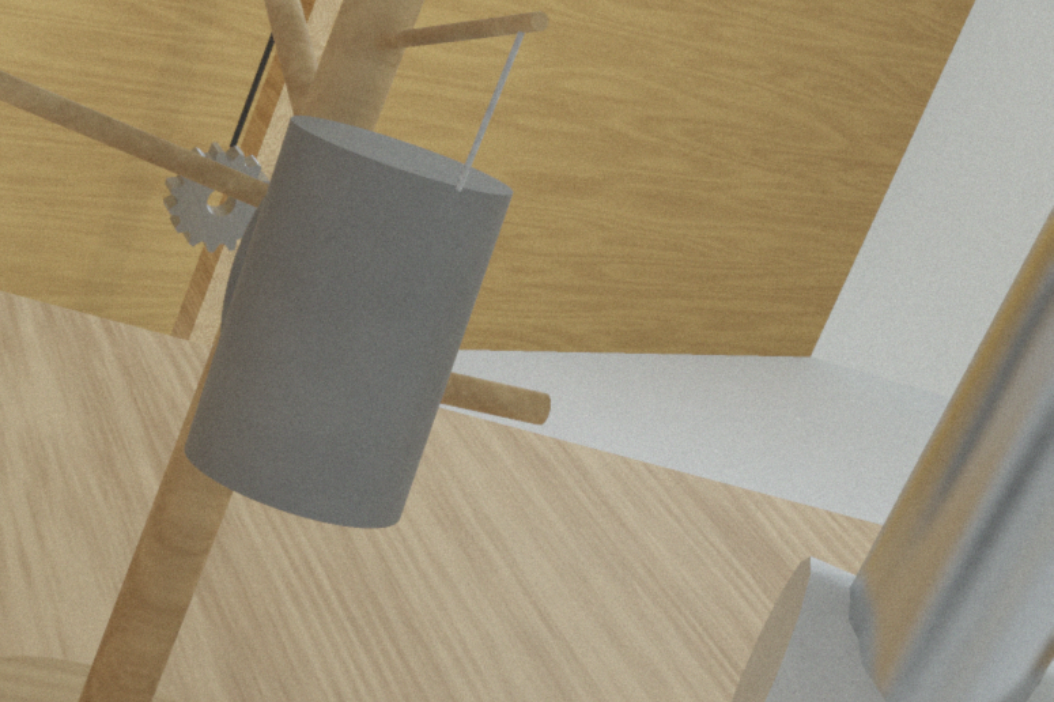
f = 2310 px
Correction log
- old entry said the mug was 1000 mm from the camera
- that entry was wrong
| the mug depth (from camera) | 617 mm |
